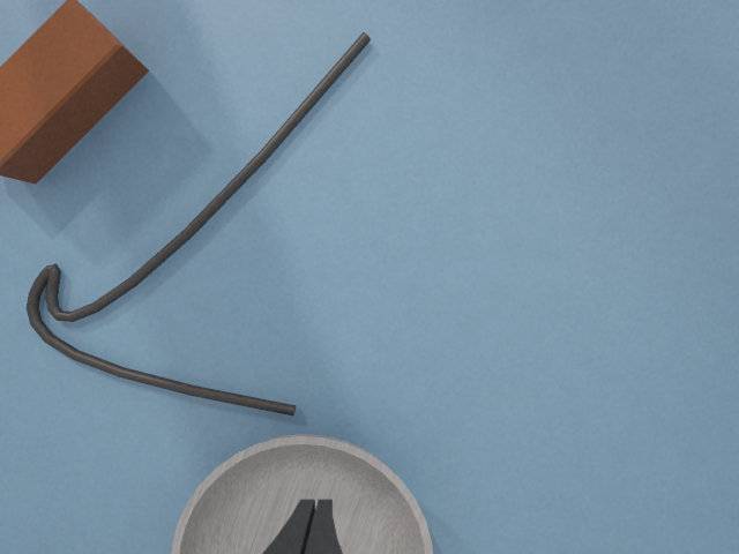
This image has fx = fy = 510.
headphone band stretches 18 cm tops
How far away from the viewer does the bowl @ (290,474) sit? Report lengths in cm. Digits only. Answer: 21.5
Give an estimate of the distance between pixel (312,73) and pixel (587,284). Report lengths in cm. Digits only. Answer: 14.7
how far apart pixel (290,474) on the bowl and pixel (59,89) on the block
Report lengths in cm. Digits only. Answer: 17.4
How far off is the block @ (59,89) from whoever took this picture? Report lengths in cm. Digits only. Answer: 18.8
